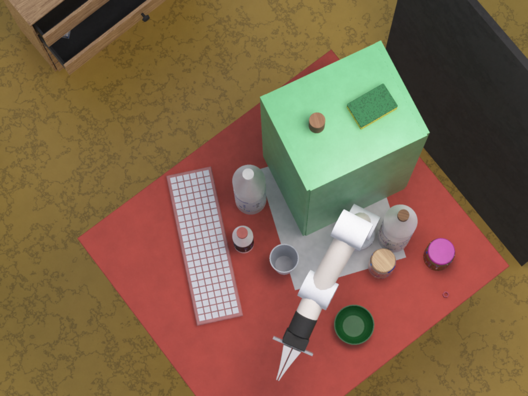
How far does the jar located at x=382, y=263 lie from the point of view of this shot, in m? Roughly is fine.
About 3.5 m.
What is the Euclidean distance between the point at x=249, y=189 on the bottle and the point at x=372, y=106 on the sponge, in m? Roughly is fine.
About 0.5 m.
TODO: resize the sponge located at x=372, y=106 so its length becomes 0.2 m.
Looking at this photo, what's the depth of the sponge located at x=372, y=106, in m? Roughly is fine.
About 3.1 m.
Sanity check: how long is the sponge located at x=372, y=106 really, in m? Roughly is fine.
About 0.1 m.
